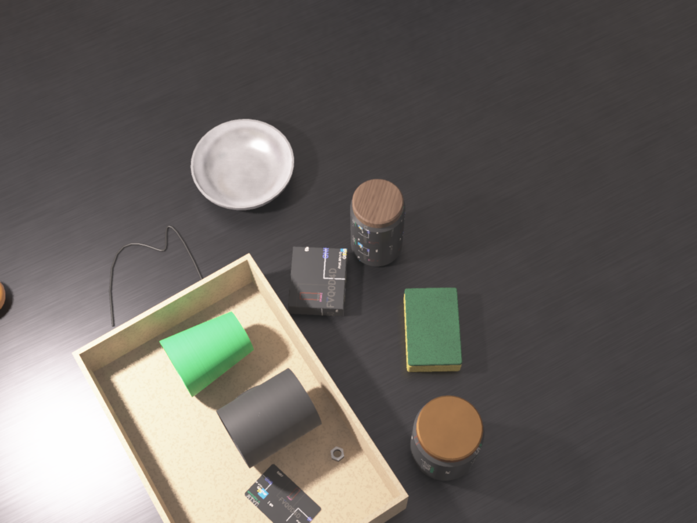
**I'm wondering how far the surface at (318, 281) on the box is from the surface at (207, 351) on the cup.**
Approx. 0.188m.

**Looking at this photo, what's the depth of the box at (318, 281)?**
Approx. 1.319m.

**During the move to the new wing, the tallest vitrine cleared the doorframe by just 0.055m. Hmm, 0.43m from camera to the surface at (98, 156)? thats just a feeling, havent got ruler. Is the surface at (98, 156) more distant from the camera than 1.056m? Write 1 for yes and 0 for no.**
1

